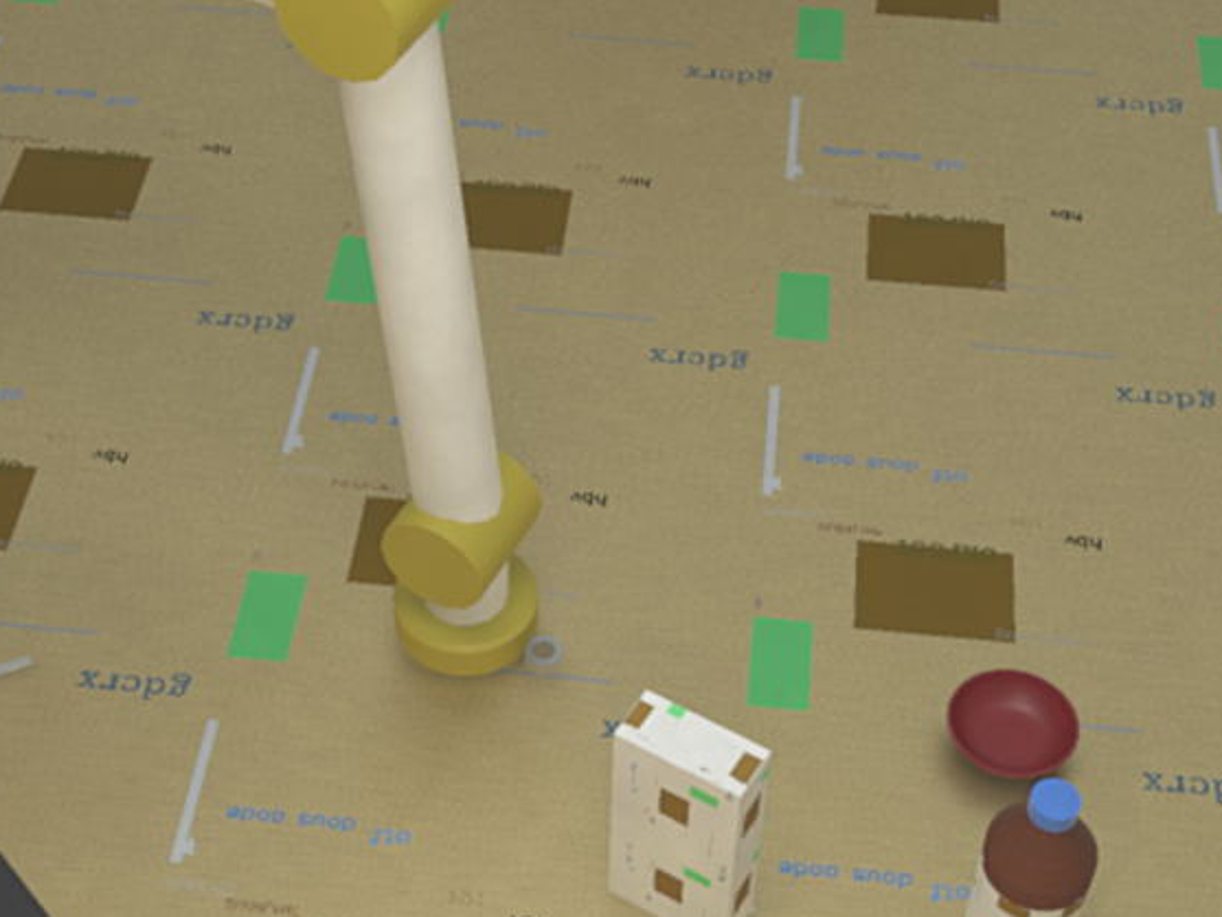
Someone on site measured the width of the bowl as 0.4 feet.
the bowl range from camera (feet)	7
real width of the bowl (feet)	0.4
